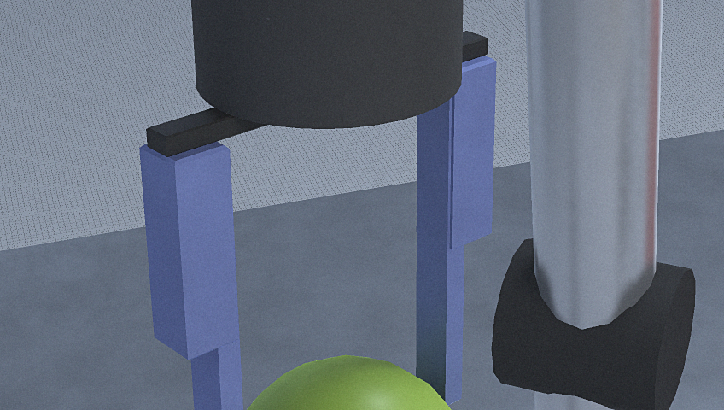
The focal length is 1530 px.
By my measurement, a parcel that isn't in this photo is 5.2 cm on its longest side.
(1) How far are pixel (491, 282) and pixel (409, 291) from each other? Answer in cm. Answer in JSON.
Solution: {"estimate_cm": 6.4}
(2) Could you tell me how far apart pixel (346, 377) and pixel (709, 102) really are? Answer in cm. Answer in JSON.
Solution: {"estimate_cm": 252.7}
